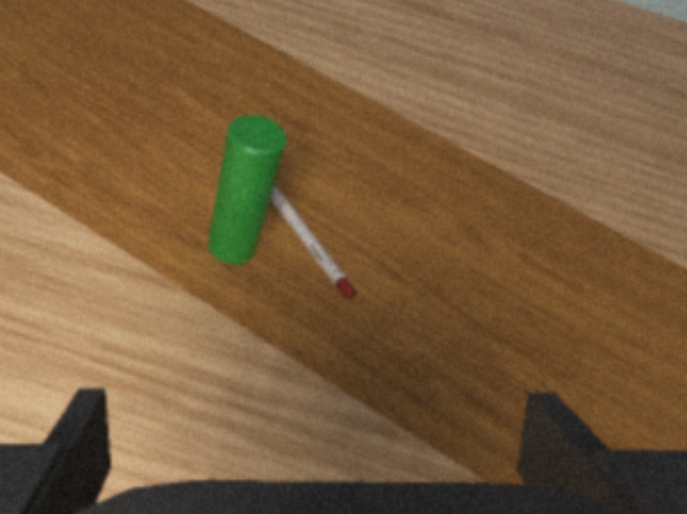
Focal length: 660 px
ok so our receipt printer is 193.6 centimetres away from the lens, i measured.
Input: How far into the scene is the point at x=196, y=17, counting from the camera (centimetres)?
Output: 48.2
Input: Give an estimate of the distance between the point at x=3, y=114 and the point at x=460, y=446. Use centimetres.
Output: 30.9
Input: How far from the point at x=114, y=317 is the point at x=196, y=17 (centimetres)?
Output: 27
